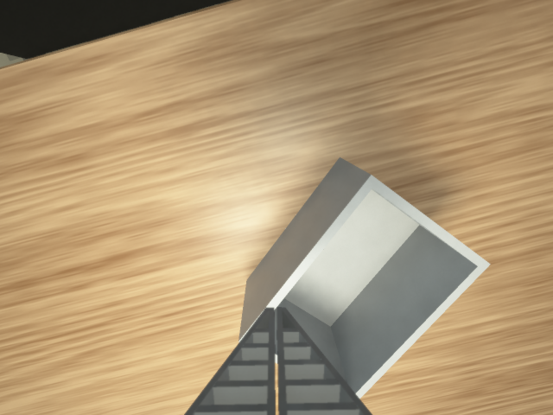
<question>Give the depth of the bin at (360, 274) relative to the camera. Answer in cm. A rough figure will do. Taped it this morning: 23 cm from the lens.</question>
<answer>23 cm</answer>
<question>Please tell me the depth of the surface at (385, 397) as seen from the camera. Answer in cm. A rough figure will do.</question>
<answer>27 cm</answer>
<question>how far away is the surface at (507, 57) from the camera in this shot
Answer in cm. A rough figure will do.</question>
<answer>19 cm</answer>
